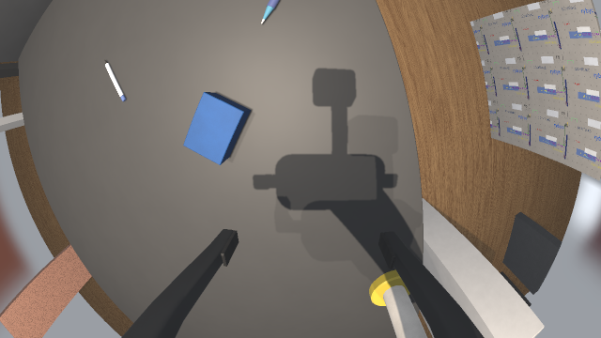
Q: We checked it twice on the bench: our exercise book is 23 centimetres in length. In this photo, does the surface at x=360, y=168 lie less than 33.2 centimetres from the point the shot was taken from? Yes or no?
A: yes
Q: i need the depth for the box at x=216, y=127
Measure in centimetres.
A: 22.2 centimetres
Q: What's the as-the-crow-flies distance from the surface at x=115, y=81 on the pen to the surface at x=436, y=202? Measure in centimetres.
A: 172.2 centimetres
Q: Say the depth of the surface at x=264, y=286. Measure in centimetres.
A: 34.5 centimetres
